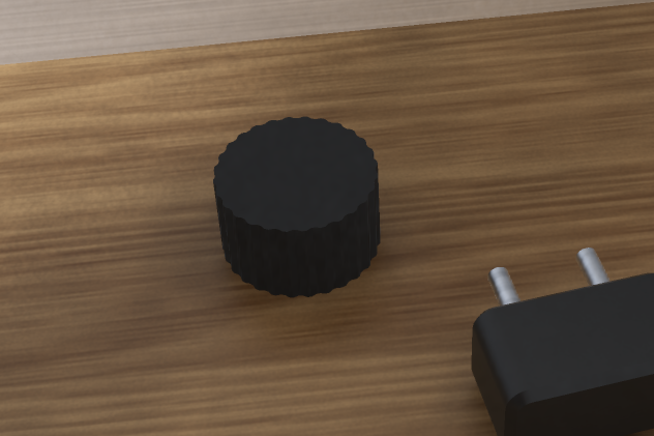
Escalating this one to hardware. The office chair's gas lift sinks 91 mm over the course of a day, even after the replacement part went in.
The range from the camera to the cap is 311 mm.
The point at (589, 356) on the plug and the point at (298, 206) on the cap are 69 mm apart.
